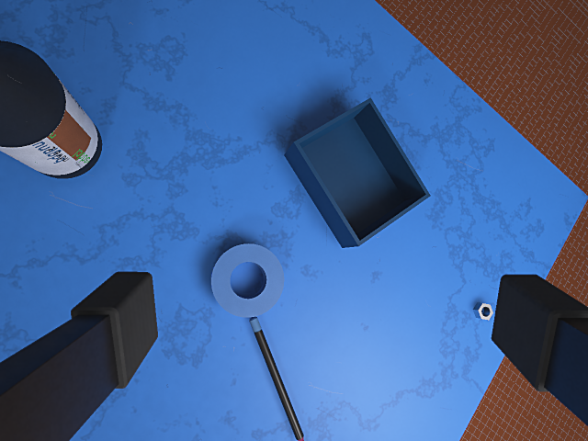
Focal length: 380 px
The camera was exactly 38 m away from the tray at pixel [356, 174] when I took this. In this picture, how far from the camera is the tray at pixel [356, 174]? That 38 m doesn't fit this picture. I'd estimate 38 cm.
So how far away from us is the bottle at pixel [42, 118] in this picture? 22.2 cm
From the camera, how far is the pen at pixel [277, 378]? 33.5 cm
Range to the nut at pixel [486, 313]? 39.7 cm
